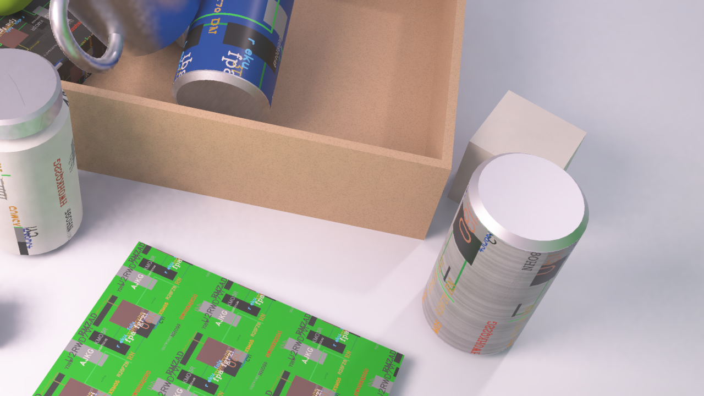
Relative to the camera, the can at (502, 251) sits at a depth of 463 millimeters.
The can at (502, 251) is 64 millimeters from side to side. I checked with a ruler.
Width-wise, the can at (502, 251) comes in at 64 millimeters.
